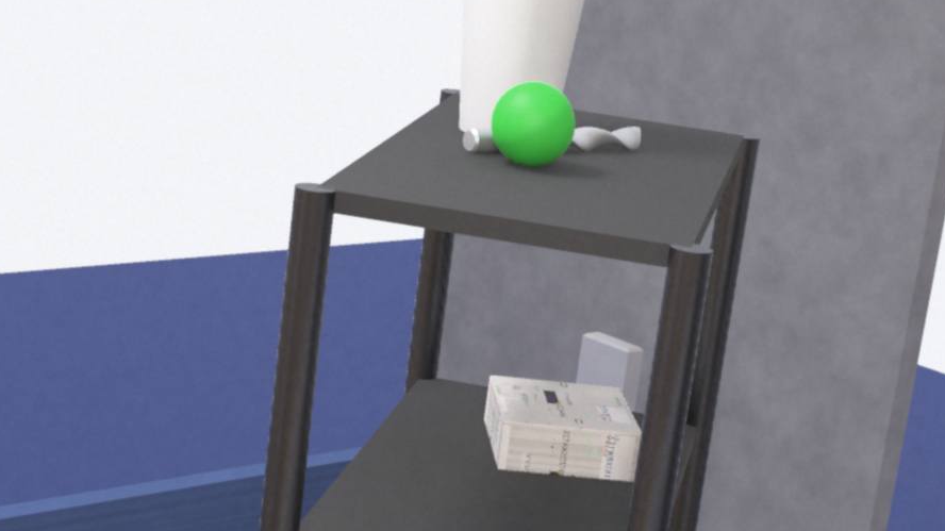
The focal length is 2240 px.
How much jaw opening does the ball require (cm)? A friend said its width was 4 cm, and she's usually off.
3.9
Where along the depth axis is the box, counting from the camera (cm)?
114.4
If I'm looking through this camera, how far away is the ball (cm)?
103.5
